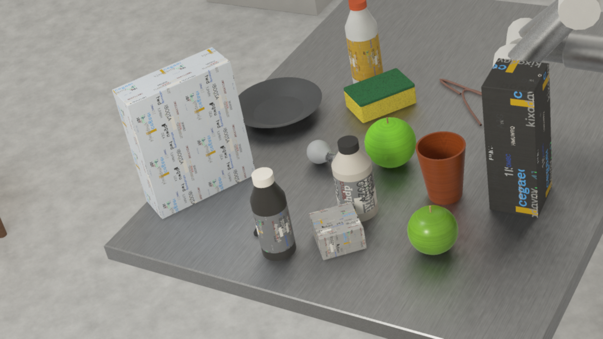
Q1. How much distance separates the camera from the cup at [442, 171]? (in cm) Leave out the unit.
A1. 151

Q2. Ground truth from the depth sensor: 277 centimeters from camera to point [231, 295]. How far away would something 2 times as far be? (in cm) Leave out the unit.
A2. 554

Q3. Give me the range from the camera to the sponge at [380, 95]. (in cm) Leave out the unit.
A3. 174

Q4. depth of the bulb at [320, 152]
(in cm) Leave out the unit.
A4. 166

